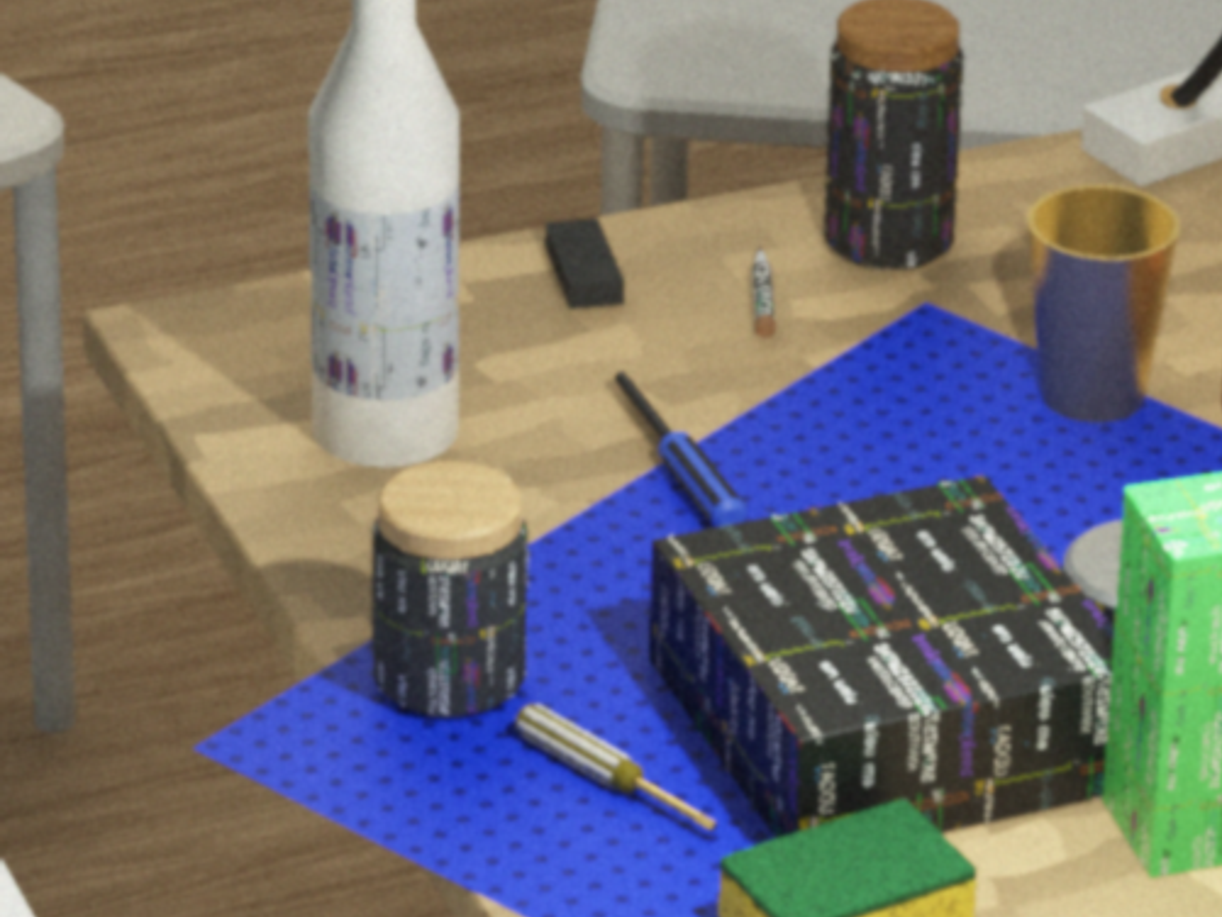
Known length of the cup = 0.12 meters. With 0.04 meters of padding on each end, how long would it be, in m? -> 0.2
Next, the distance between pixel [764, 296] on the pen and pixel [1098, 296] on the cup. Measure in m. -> 0.21
